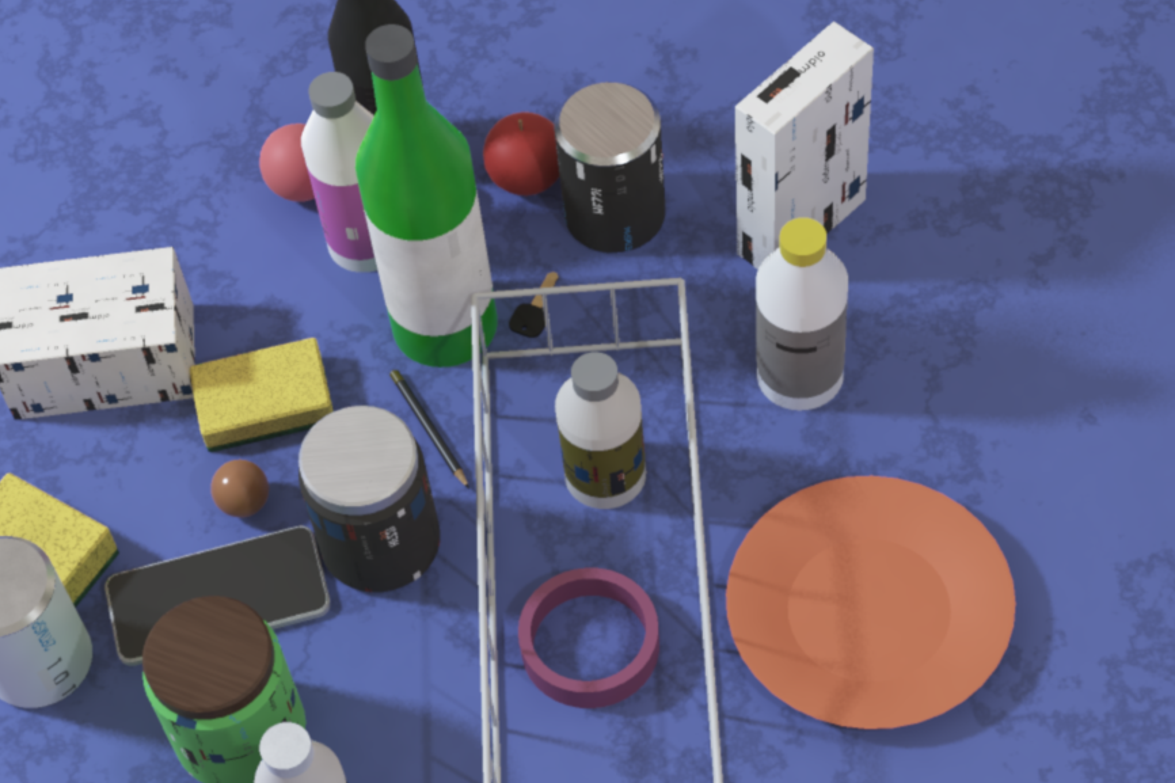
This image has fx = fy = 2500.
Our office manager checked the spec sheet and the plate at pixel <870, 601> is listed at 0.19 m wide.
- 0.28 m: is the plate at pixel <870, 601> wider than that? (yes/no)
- No
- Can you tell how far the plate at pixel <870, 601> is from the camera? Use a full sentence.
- Relative to the camera, the plate at pixel <870, 601> sits at a depth of 1.68 m.
